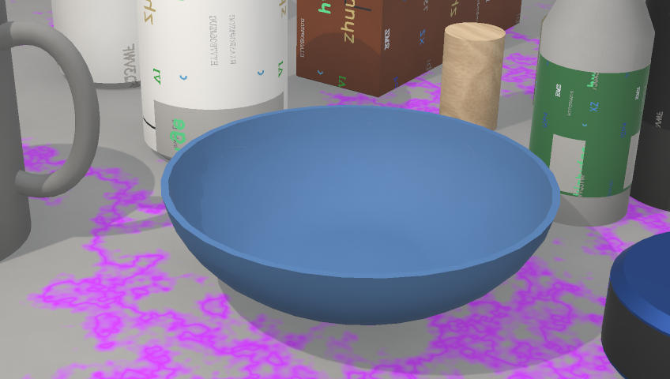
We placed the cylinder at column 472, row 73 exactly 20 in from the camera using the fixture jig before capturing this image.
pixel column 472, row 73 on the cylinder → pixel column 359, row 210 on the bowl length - 4.4 in
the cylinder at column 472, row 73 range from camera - 20 in
